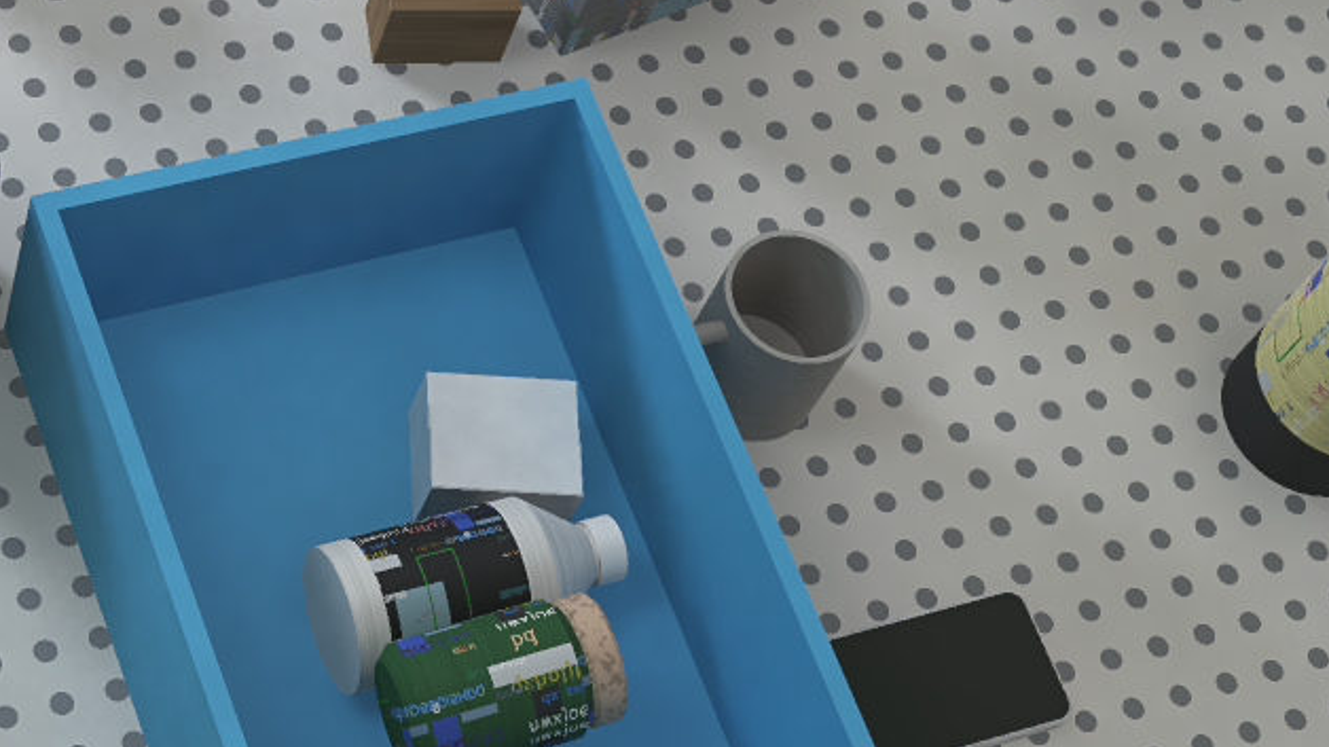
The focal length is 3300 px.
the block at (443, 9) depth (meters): 1.6
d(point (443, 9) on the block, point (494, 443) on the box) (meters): 0.2
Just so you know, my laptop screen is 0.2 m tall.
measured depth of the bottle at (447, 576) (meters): 1.4
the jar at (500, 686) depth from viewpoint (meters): 1.4
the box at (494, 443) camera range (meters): 1.5
